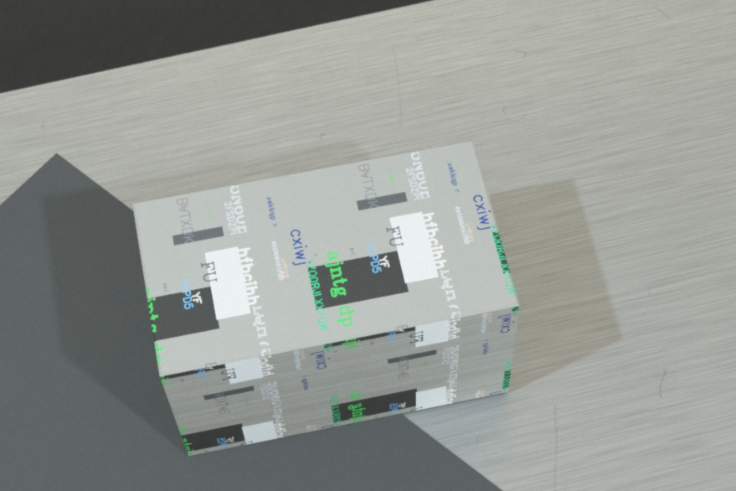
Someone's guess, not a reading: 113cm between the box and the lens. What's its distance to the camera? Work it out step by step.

Actual span ≈ 12.3 cm
Edge pixels: (153, 331), (507, 264)
Span in pixels = √((507 − 153)² + (331 − 264)²) = 360 px
Focal length ≈ 1540 px
Depth = focal length × actual span / span in pixels = 1540 × 12.3 / 360 = 52.6 cm
